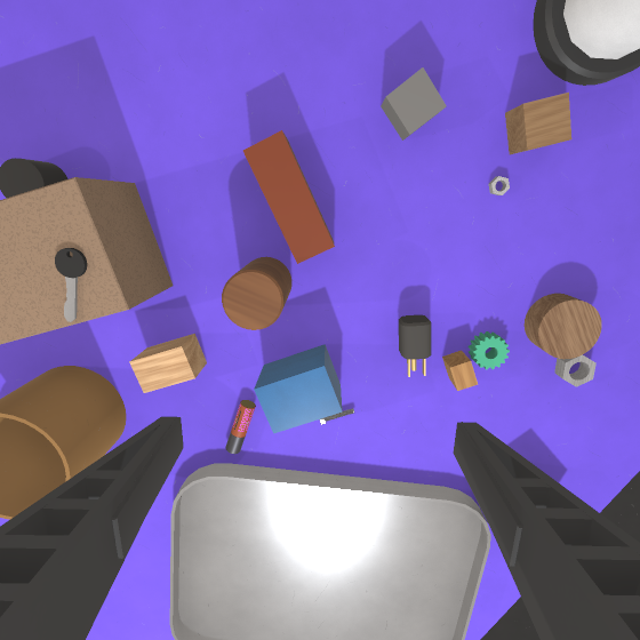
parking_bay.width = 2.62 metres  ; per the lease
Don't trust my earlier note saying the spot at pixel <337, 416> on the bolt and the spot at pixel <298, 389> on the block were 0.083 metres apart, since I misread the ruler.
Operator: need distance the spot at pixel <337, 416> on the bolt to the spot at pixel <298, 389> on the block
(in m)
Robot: Roughly 0.073 m
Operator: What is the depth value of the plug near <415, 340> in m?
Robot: Roughly 0.332 m
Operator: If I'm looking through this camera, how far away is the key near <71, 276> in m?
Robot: Roughly 0.264 m
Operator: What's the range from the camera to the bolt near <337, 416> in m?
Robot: Roughly 0.376 m
